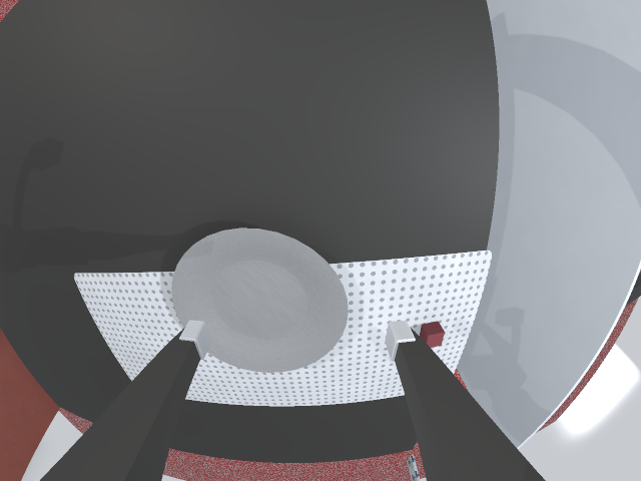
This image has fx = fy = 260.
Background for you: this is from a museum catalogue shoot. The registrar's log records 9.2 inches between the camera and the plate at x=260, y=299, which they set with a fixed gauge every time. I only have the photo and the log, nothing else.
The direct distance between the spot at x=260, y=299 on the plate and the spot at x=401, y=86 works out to 8.6 inches.
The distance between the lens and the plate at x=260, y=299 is 9.2 inches.
